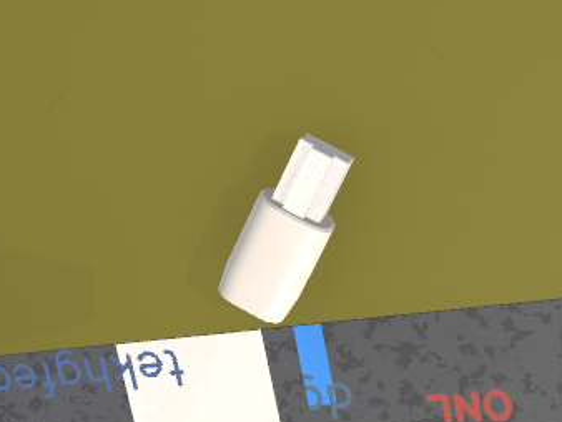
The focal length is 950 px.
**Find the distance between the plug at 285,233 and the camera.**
roughly 20.3 cm

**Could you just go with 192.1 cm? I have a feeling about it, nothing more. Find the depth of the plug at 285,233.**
roughly 20.3 cm

